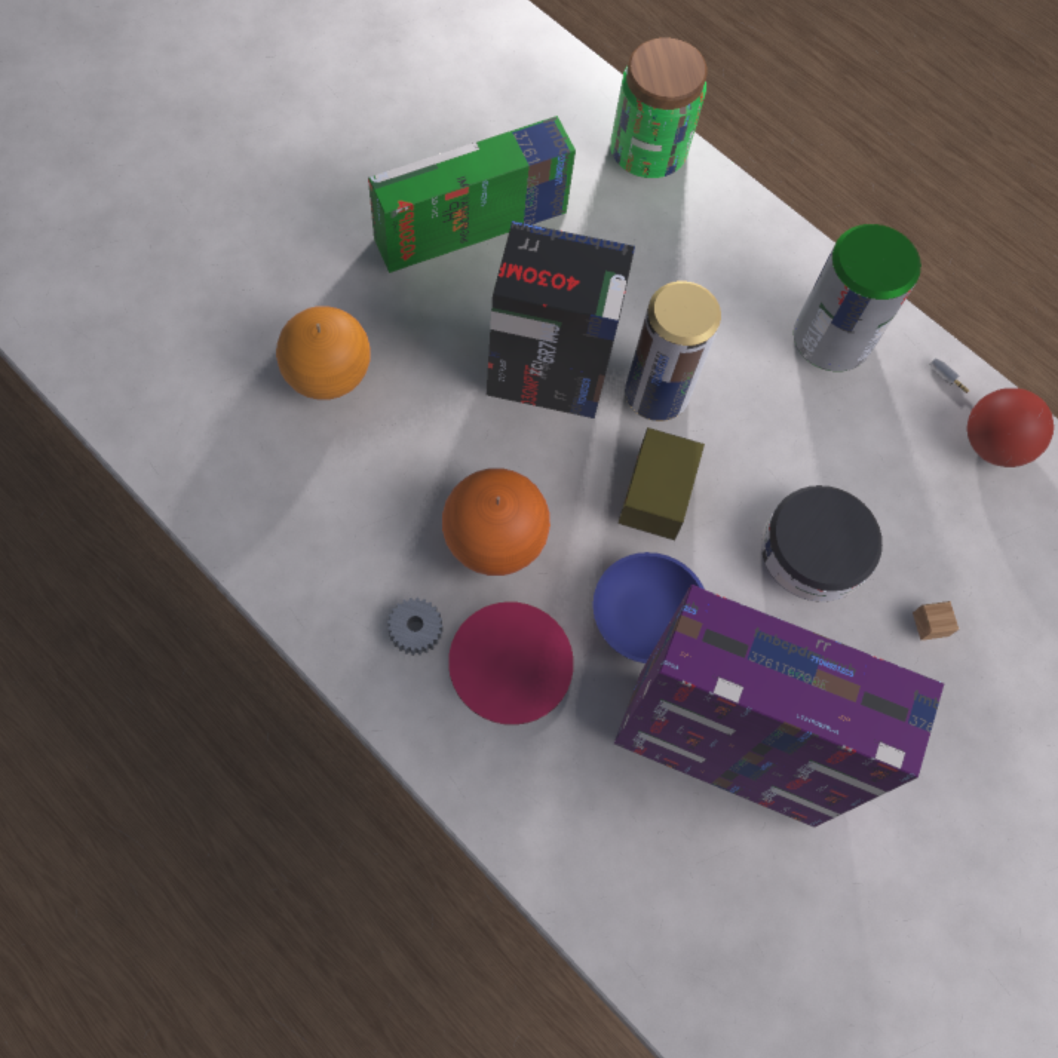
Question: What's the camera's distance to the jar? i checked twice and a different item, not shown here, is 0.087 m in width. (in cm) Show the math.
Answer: Actual span ≈ 6.7 cm
Edge pixels: (618, 98), (698, 117)
Span in pixels = √((698 − 618)² + (117 − 98)²) = 82 px
Focal length ≈ 1250 px
Depth = focal length × actual span / span in pixels = 1250 × 6.7 / 82 = 102.1 cm
